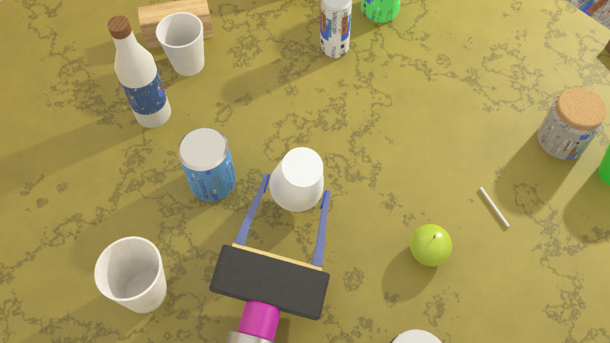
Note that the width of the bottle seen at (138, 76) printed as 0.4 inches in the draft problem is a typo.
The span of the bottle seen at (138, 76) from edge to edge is 2.3 inches.
